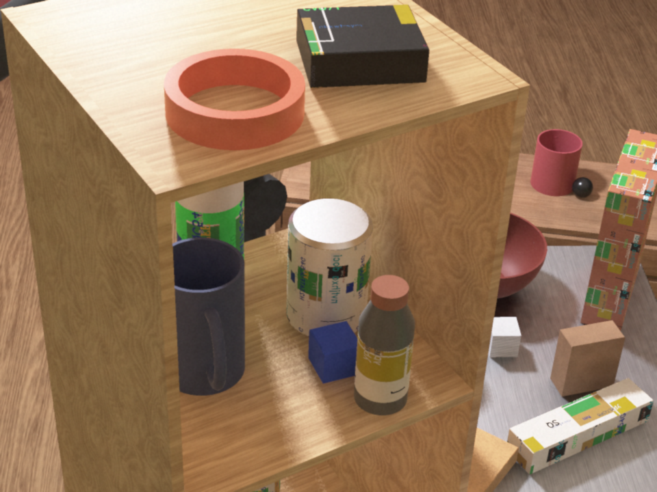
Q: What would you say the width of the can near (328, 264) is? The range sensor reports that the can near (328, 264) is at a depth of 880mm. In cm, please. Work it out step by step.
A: Depth = 88.0 cm (given)
Edges: (287, 266), (369, 268)
Apparent size = sqrt((369 - 287)**2 + (268 - 266)**2) = 82 px
Focal length ~ 1250 px
Actual size = depth * apparent size / focal length = 88.0 * 82 / 1250 = 5.8 cm
